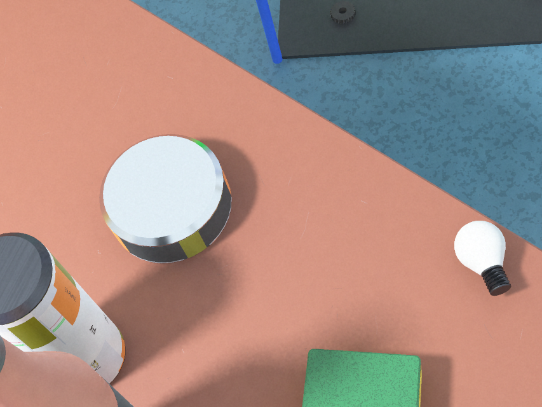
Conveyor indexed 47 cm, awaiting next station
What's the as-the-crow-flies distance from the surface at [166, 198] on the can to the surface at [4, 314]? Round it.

16 cm

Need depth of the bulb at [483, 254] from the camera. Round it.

55 cm

